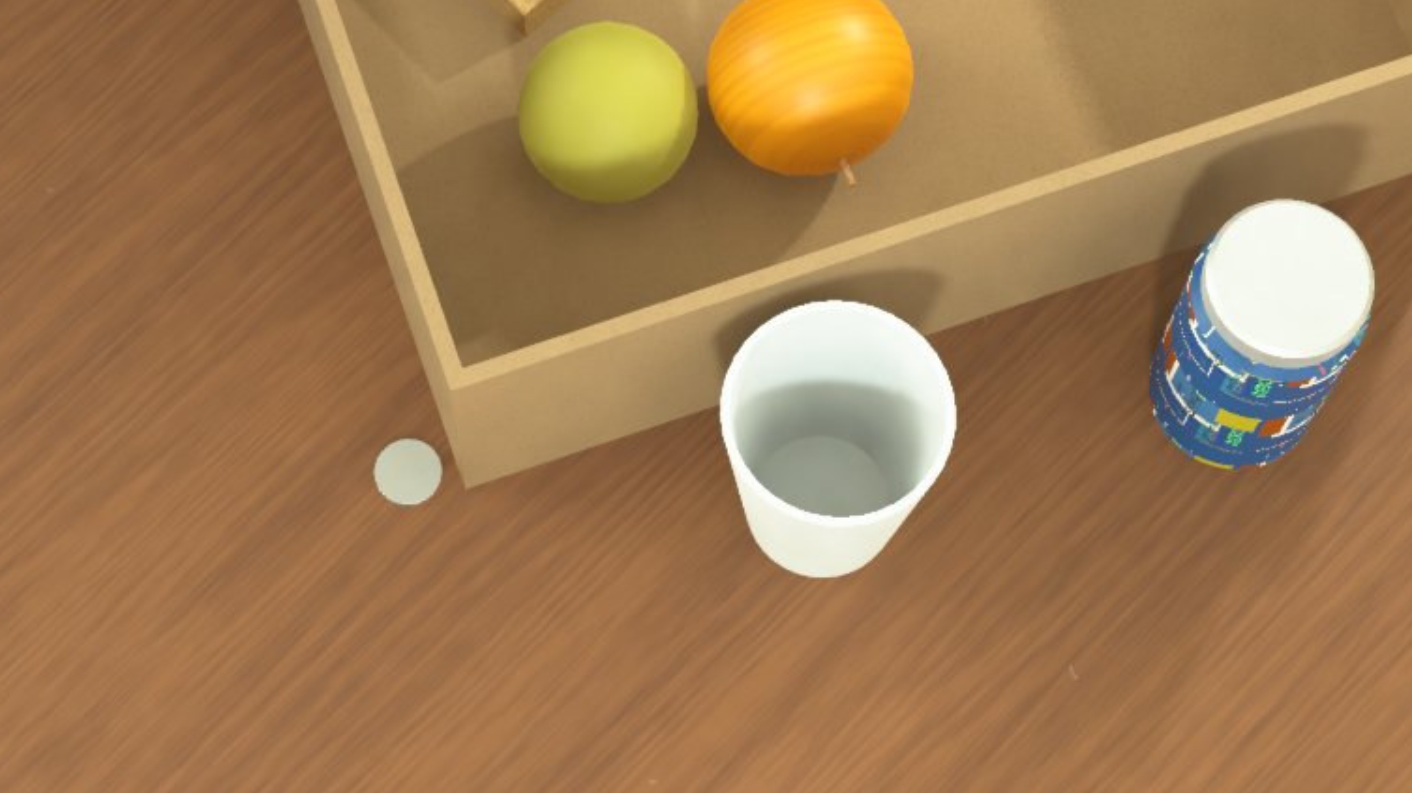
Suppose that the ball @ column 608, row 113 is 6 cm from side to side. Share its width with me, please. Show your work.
Actual span = 6.0 cm (your figure)
Answer: 6.0 cm
